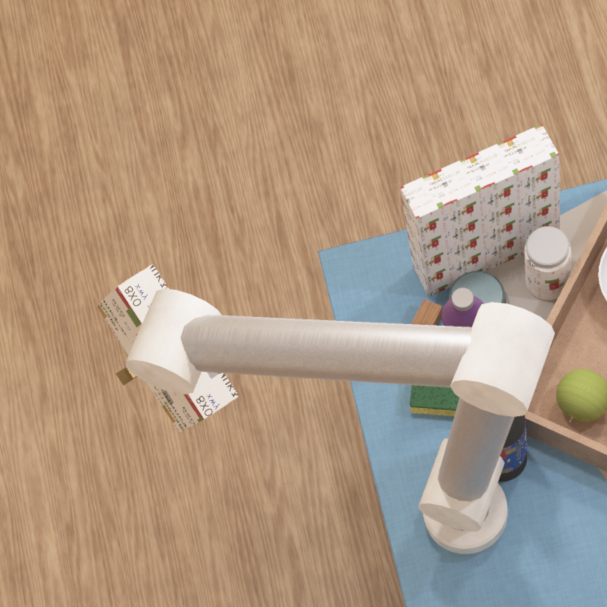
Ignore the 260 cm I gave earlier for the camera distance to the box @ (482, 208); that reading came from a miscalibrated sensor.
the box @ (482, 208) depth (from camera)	300 cm
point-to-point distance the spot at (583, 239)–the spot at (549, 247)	16 cm
